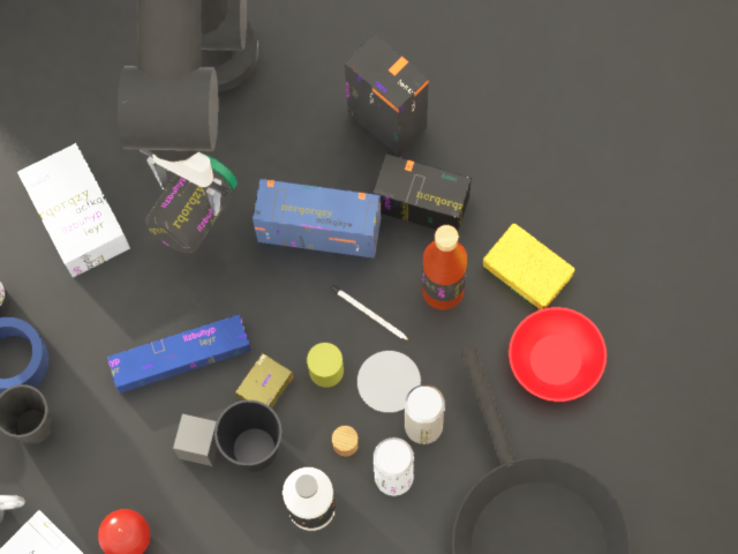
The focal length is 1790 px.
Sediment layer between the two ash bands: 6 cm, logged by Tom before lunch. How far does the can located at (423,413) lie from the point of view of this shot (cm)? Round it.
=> 236 cm.
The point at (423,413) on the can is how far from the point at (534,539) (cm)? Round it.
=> 25 cm.
